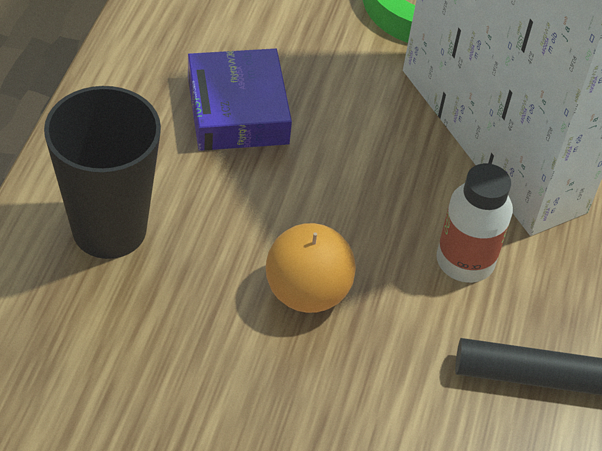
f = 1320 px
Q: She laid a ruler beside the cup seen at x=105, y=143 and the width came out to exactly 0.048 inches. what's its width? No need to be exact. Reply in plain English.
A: It looks closer to 3 inches, so I'd double-check that 0.048 inches.
